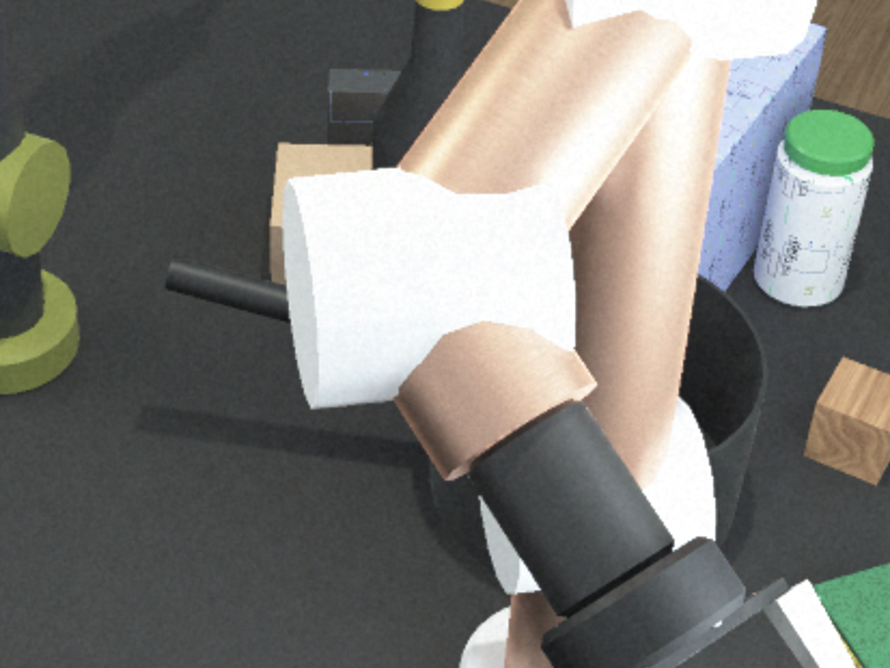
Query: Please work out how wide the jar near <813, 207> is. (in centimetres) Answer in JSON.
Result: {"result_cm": 6.1}
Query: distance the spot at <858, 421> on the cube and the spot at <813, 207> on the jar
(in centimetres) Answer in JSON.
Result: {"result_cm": 16}
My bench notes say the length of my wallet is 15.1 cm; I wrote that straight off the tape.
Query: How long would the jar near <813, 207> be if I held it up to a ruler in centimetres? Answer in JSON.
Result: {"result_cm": 13.8}
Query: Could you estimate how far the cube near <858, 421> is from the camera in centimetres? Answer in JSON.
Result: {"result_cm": 119}
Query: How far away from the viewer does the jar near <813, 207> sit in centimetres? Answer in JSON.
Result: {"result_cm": 127.8}
